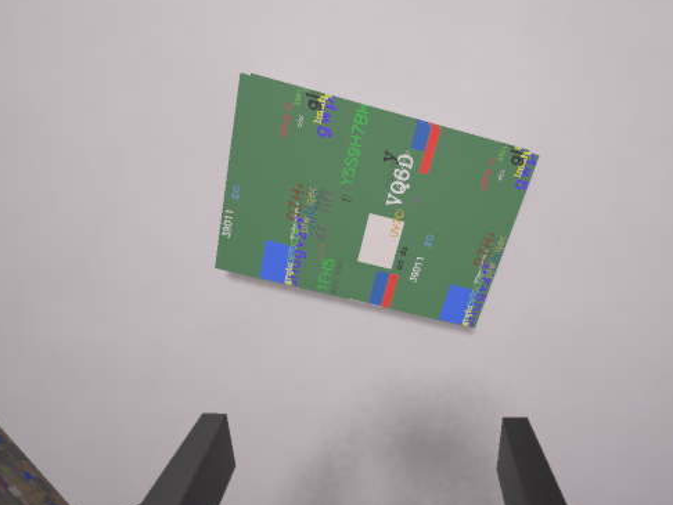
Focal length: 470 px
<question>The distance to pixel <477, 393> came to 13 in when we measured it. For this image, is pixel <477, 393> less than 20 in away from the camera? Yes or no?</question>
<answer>yes</answer>
